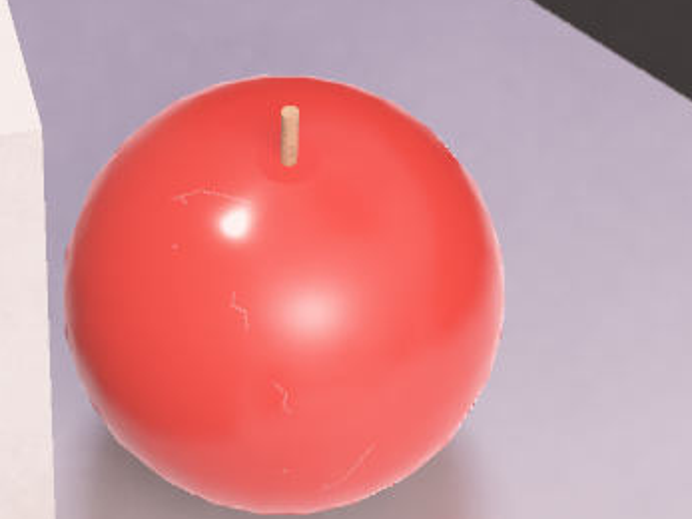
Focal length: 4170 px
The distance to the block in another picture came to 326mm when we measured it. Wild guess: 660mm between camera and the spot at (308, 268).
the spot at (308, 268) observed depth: 589mm
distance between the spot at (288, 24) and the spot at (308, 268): 115mm
